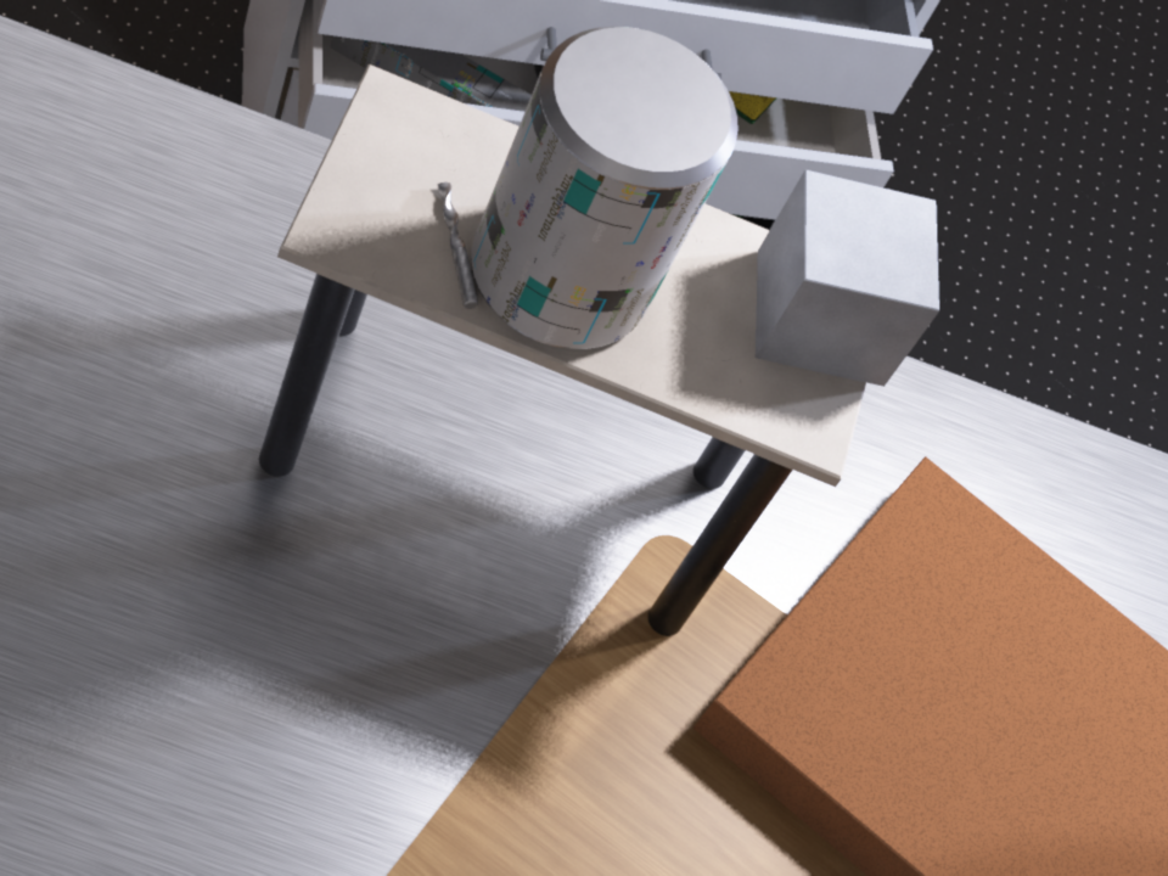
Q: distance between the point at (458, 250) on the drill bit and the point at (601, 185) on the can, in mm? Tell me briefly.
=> My estimate is 105 mm.
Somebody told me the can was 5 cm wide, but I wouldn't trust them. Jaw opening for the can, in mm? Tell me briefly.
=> Close to 71 mm.
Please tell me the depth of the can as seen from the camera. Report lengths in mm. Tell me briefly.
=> 777 mm or so.
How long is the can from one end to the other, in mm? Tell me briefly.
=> Probably 126 mm.
